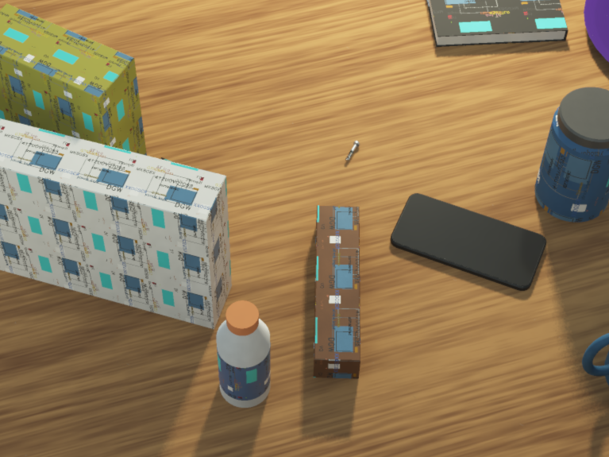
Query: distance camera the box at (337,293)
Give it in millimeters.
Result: 1280
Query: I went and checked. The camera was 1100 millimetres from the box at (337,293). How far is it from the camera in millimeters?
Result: 1100
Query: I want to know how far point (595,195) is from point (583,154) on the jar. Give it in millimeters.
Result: 62
